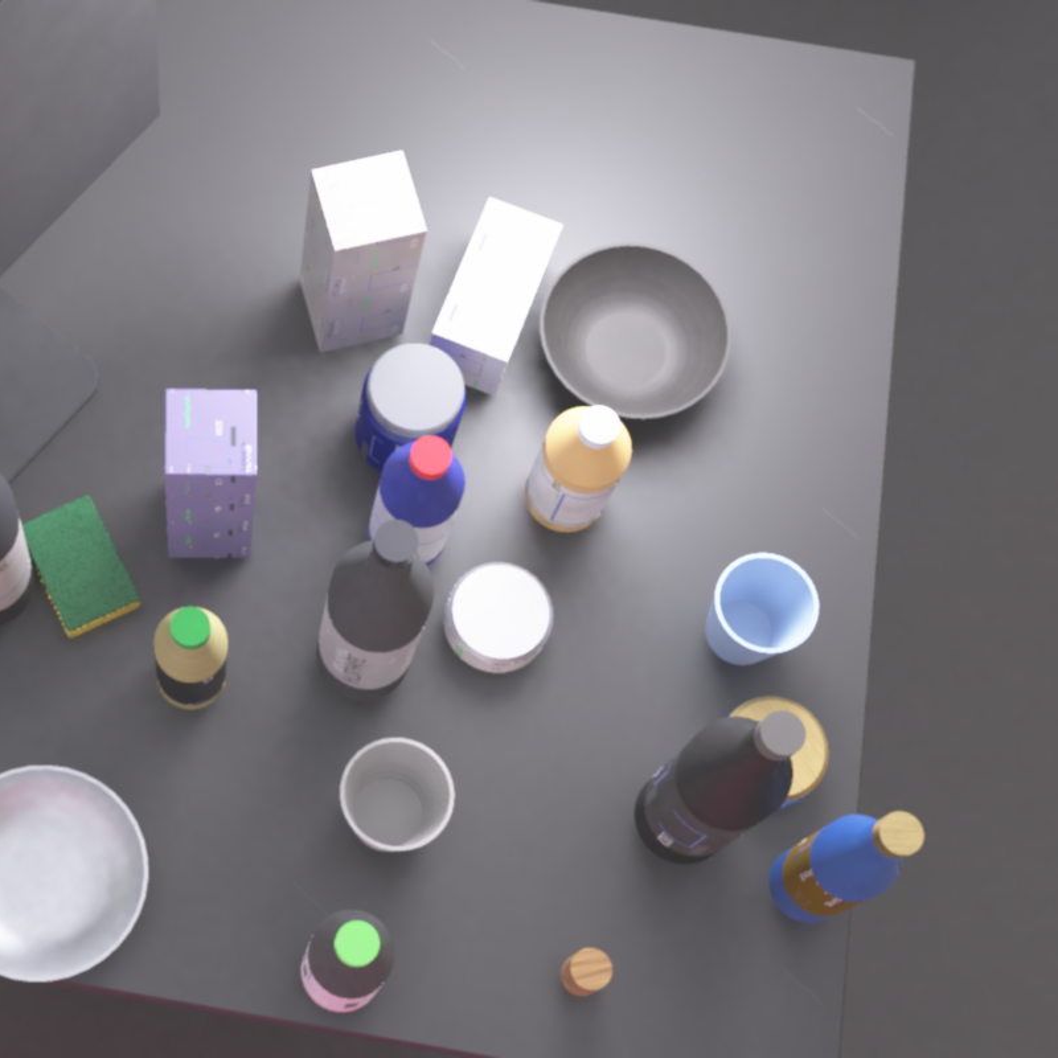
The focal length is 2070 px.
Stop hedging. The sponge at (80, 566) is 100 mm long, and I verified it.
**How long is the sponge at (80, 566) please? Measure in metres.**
0.1 m.

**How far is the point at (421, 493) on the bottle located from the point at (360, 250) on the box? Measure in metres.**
0.19 m

